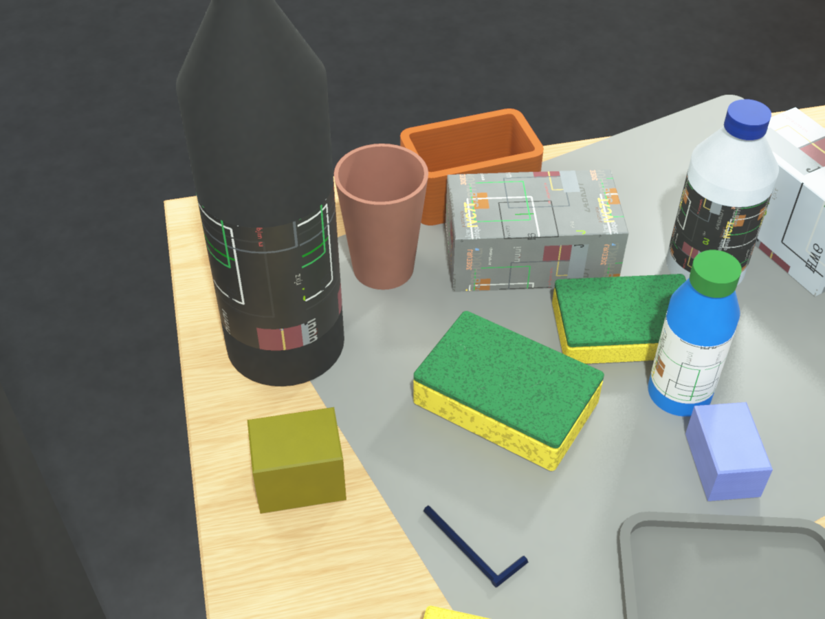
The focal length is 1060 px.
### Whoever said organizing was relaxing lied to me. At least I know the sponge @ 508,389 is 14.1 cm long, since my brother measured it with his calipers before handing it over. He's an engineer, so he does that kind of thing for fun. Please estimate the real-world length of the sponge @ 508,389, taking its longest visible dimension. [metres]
0.141 metres

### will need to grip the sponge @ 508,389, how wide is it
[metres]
~0.095 metres

